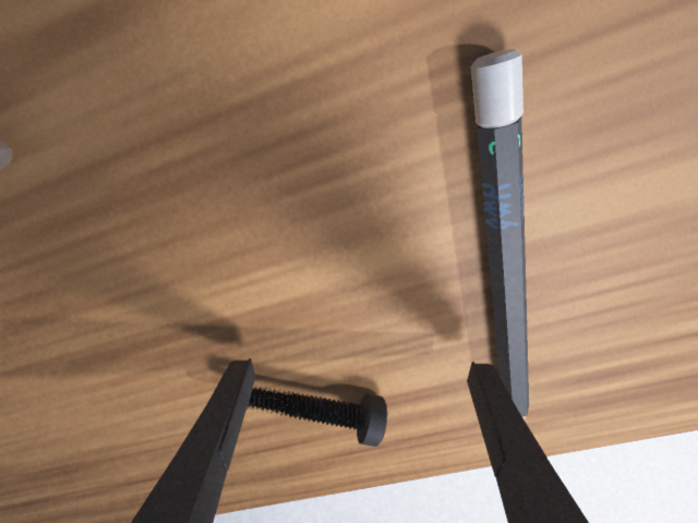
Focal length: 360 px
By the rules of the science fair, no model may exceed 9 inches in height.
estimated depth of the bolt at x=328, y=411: 4.4 inches
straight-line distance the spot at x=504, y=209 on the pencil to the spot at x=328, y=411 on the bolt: 3.1 inches
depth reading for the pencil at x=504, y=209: 3 inches
